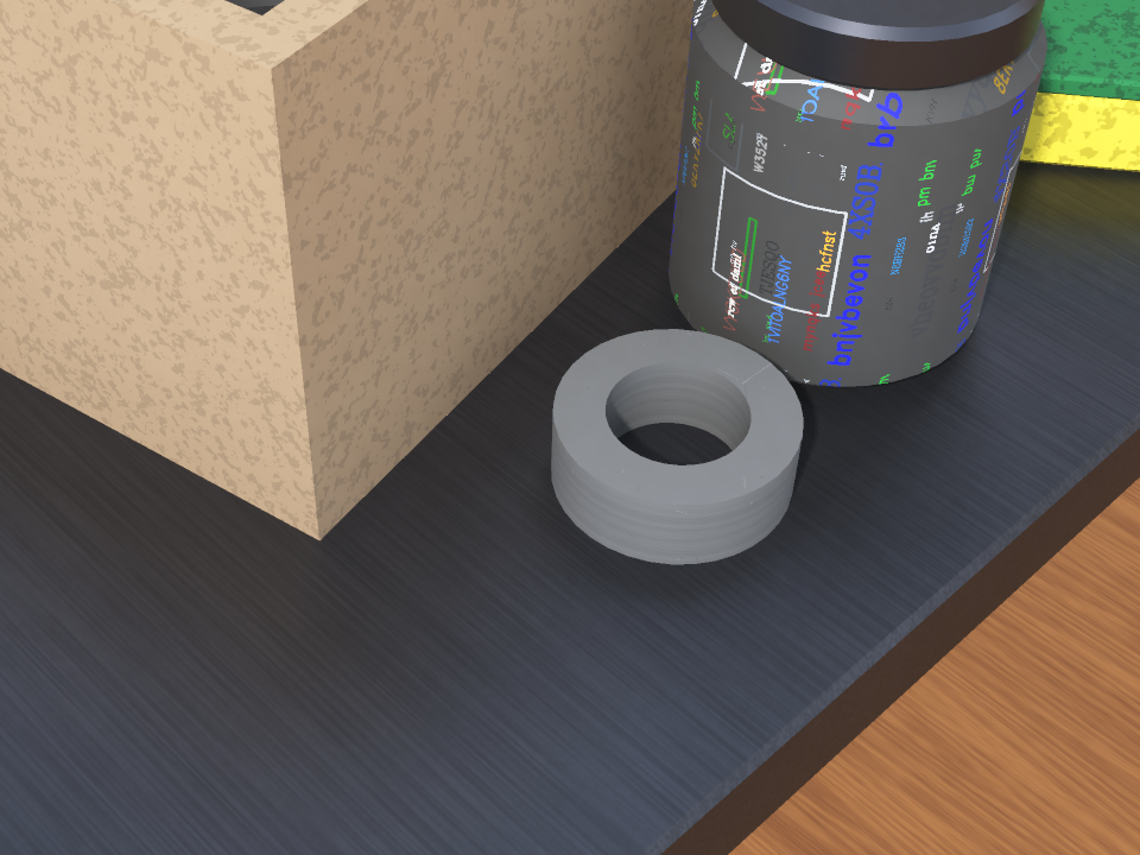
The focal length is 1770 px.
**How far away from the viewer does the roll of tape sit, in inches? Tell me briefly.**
About 14.5 in.

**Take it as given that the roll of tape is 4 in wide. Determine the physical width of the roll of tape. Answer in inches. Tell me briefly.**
4 in, as you mentioned.

